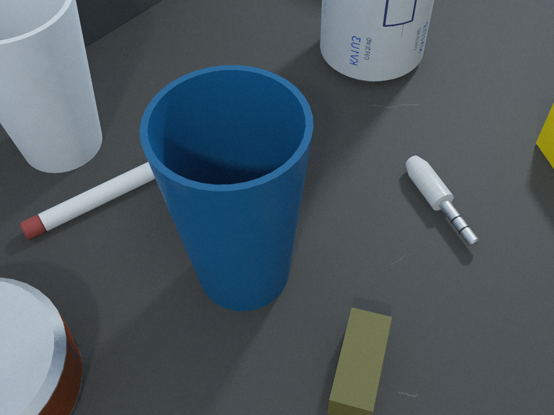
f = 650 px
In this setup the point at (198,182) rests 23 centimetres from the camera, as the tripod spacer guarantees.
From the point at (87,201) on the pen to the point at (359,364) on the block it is 17.2 centimetres.
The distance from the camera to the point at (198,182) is 23 centimetres.
